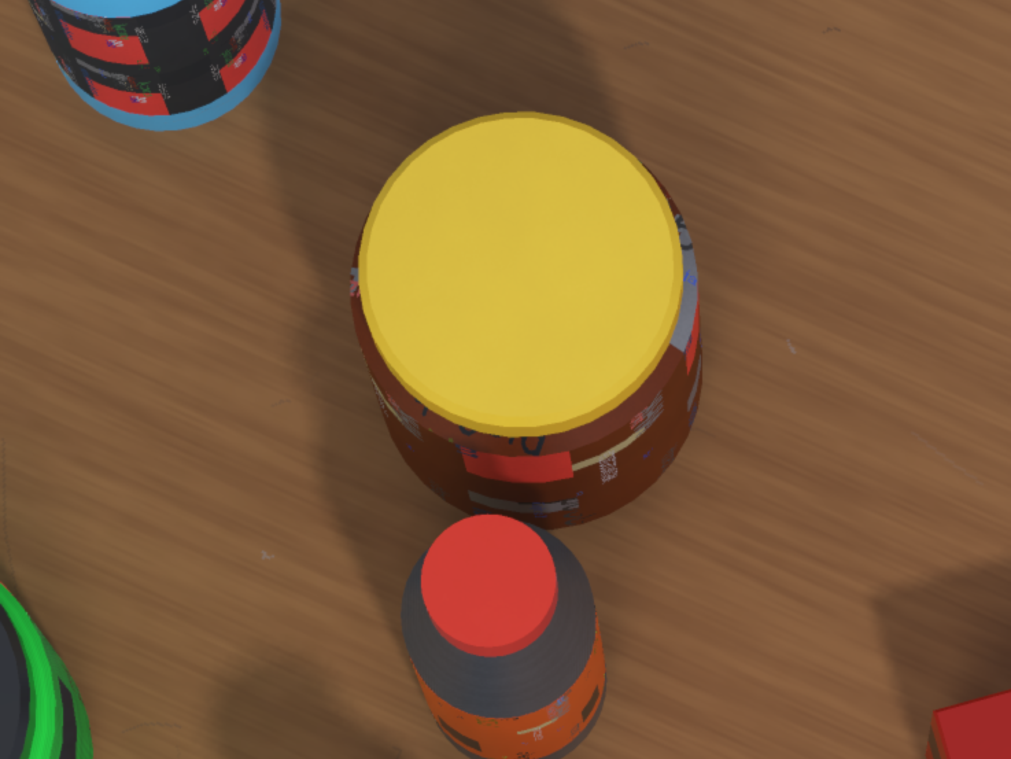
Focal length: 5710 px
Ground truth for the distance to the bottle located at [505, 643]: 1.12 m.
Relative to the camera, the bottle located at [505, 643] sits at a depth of 1.12 m.
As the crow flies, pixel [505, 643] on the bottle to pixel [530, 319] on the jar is 0.07 m.
